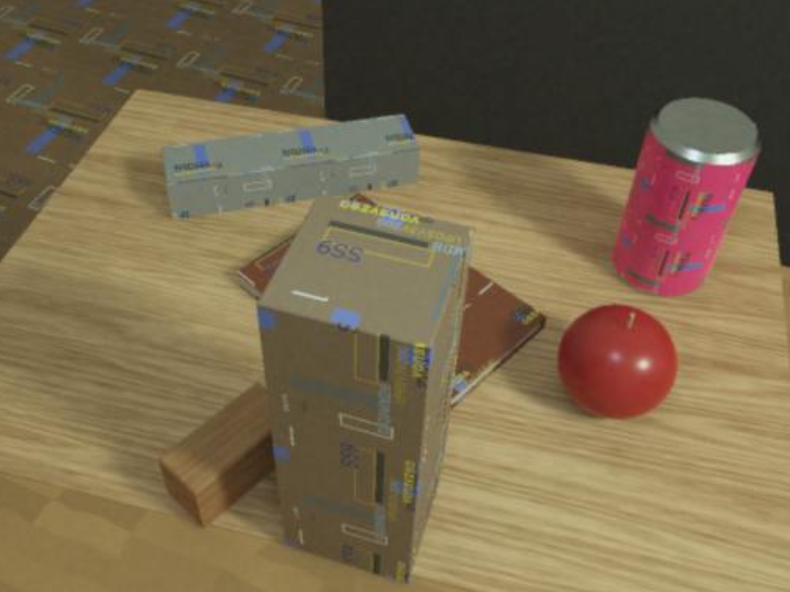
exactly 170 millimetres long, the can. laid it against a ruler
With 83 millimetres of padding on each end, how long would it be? 336 millimetres
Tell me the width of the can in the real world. 83 millimetres
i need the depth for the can 688 millimetres
